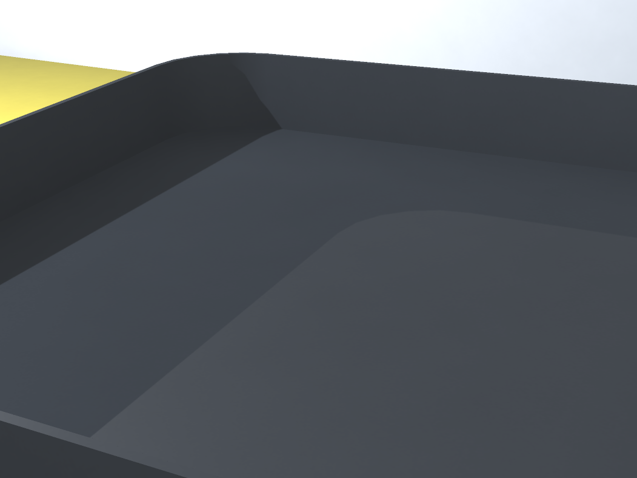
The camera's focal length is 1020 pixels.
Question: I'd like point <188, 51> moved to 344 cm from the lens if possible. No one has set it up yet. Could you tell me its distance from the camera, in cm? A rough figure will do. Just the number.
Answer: 290

